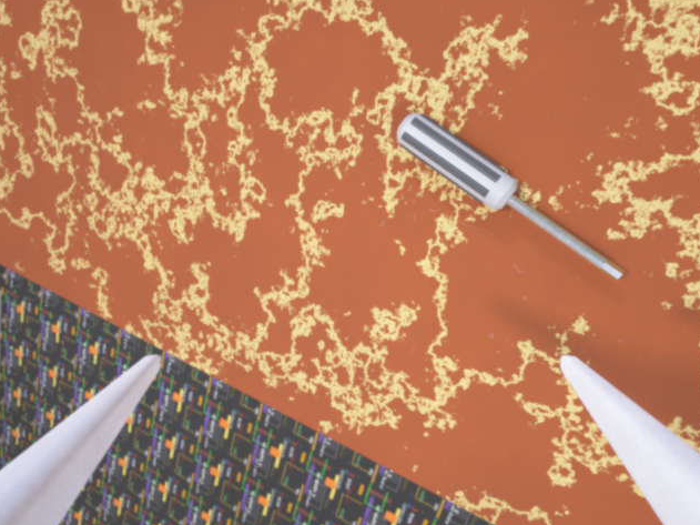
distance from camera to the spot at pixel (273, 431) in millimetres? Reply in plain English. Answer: The spot at pixel (273, 431) sits about 1410 millimeters away.
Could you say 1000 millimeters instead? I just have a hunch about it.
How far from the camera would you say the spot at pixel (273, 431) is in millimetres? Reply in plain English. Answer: 1410 millimeters, roughly.
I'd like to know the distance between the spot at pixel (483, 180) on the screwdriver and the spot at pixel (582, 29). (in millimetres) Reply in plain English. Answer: 87 millimeters
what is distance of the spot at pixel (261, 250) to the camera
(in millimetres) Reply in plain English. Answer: The camera is 351 millimeters from the spot at pixel (261, 250).
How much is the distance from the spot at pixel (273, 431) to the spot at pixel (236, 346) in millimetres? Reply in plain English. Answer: Straight line: 1119 millimeters.
